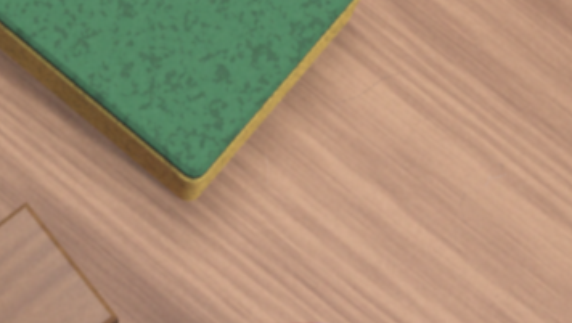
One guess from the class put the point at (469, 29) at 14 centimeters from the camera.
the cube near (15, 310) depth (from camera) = 25 centimeters
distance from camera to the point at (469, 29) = 31 centimeters
